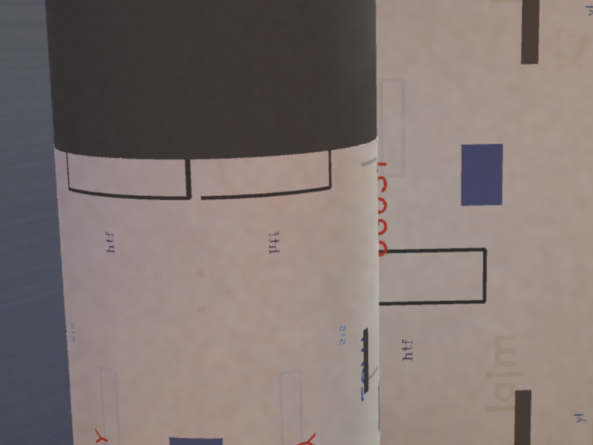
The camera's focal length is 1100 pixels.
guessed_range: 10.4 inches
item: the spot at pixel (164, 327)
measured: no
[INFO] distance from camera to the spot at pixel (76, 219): 9.5 inches
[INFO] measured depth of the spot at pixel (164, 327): 9.2 inches
